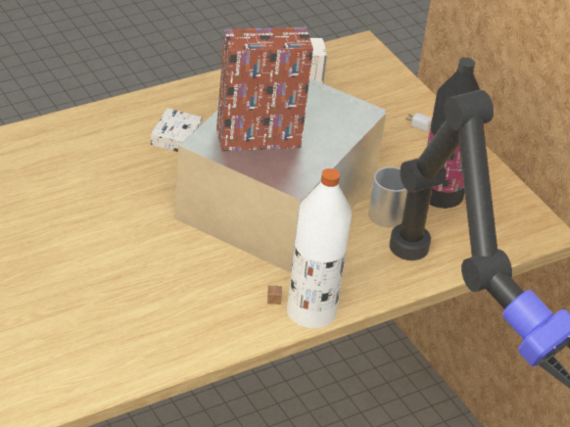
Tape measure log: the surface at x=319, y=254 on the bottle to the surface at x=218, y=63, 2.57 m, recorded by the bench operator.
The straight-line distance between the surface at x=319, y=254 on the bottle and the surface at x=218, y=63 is 2.57 m.
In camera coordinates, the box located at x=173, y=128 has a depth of 3.62 m.
